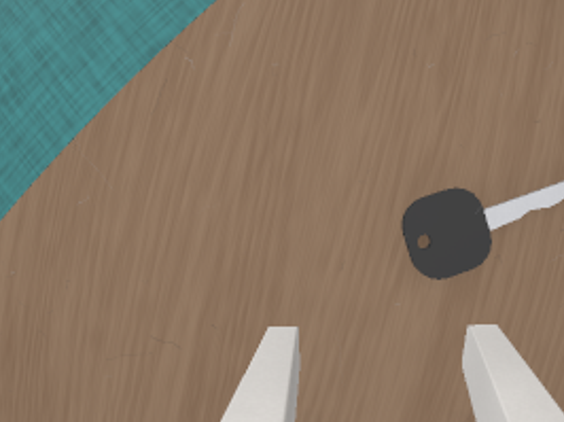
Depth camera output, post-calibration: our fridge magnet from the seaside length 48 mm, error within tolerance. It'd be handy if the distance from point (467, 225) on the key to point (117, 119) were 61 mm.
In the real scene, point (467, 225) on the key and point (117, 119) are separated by 105 mm, point to point.
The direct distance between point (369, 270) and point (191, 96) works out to 70 mm.
